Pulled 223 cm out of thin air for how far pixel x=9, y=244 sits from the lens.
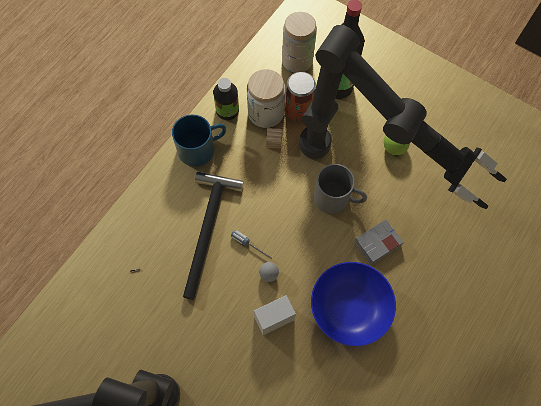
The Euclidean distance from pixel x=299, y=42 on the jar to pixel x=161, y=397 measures 83 cm.
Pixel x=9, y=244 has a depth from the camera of 202 cm.
